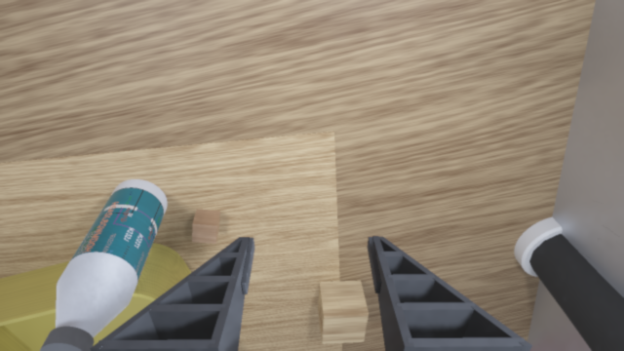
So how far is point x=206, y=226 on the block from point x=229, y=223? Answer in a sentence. From point x=206, y=226 on the block to point x=229, y=223 it is 3.8 centimetres.
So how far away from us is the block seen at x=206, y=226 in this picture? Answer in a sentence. In camera coordinates, the block seen at x=206, y=226 has a depth of 40.8 centimetres.
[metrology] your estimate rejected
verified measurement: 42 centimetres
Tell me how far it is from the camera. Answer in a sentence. Measured from the camera, the block seen at x=206, y=226 is 42 centimetres away.
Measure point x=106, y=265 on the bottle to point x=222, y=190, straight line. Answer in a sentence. As the crow flies, point x=106, y=265 on the bottle to point x=222, y=190 is 14.6 centimetres.
